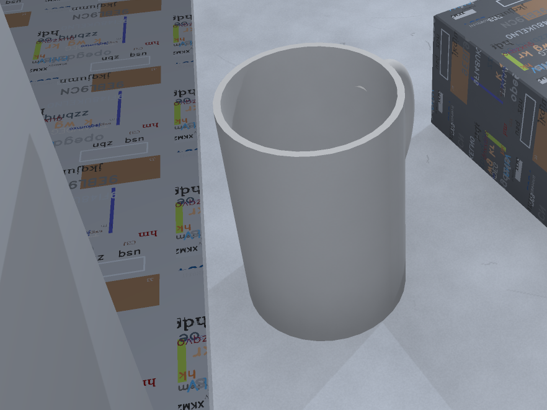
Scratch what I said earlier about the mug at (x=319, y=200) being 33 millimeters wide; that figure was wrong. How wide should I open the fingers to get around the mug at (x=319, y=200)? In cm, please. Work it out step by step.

Distance ≈ 33.9 cm
Endpoints: (232, 208), (405, 174)
Size in the image = √((405 − 232)² + (208 − 174)²) = 176 px
Focal length ≈ 820 px
True size = distance × size in the image / focal length = 33.9 × 176 / 820 = 7.3 cm
